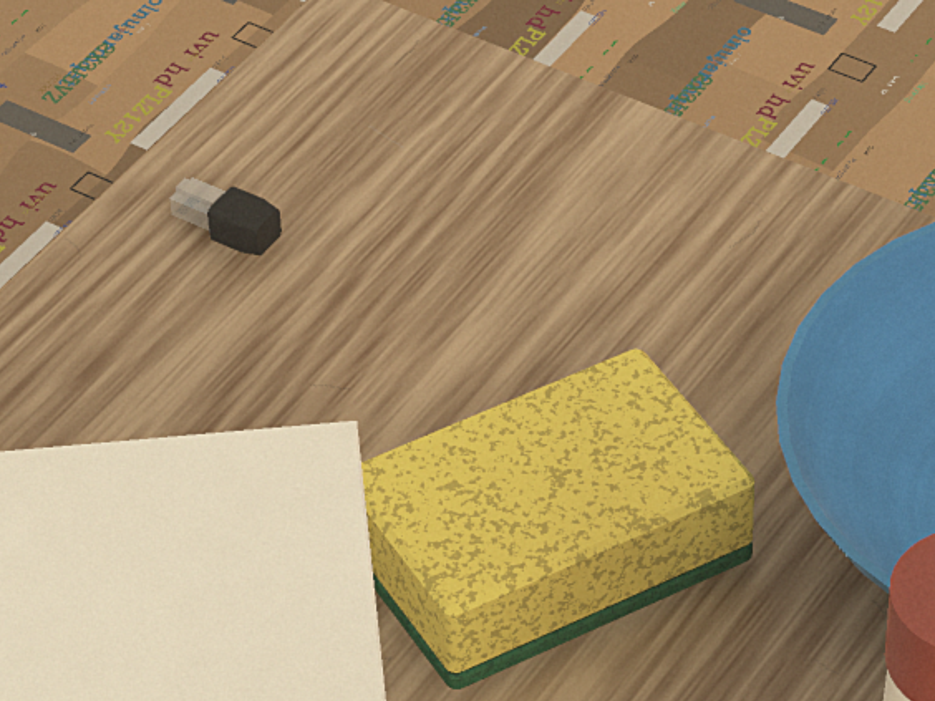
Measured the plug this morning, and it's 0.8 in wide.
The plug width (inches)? 0.8 in
